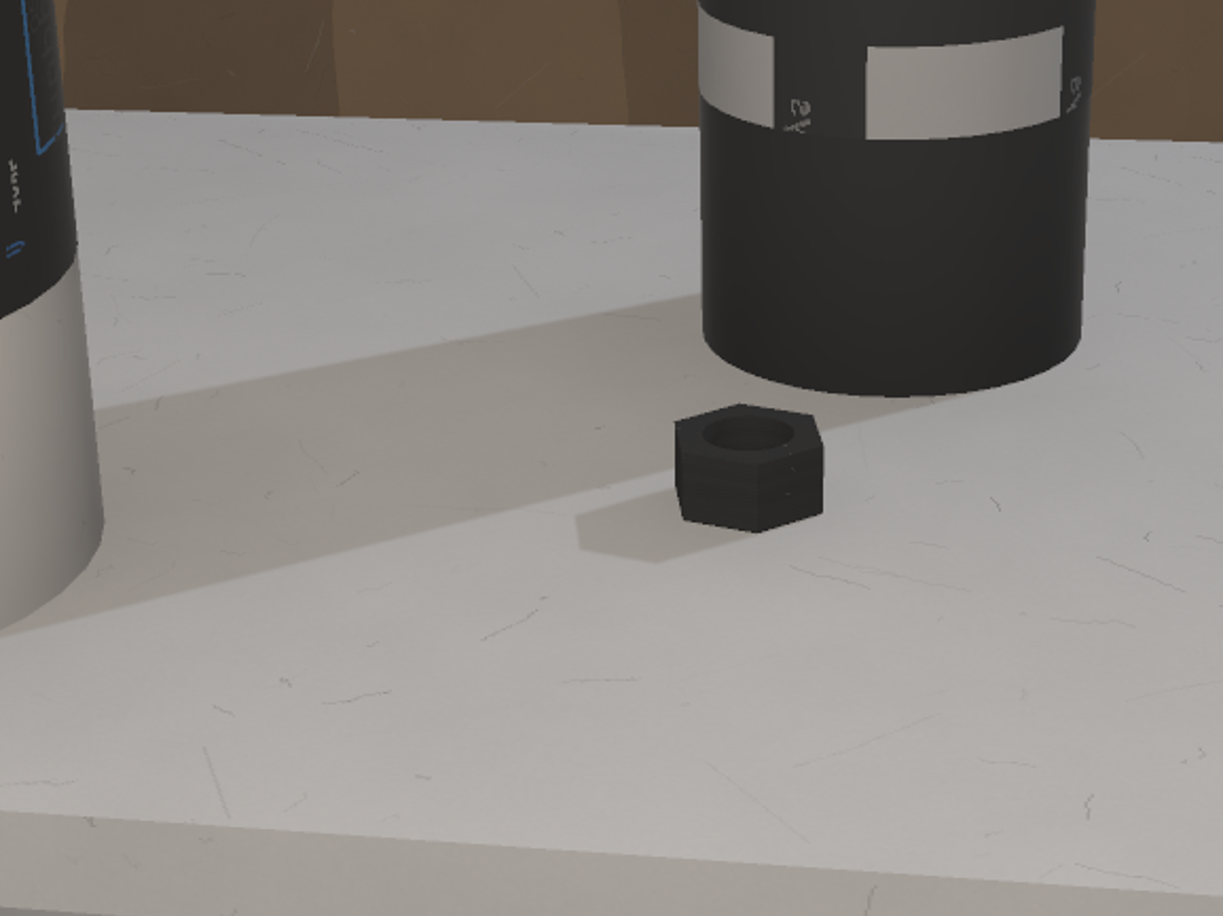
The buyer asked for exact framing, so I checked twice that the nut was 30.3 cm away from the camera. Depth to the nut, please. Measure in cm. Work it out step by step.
Distance ≈ 30.3 cm (as stated)
Answer: 30.3 cm
